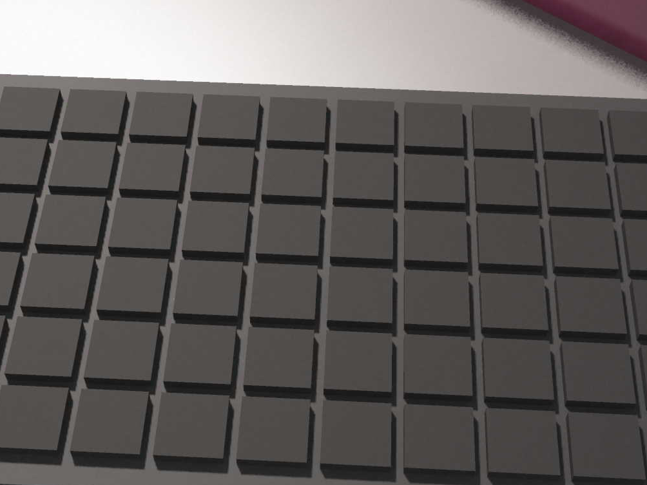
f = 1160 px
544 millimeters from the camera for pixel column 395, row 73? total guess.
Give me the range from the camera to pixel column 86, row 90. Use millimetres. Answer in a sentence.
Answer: The camera is 327 millimeters from pixel column 86, row 90.
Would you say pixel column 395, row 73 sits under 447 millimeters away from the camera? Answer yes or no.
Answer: Yes
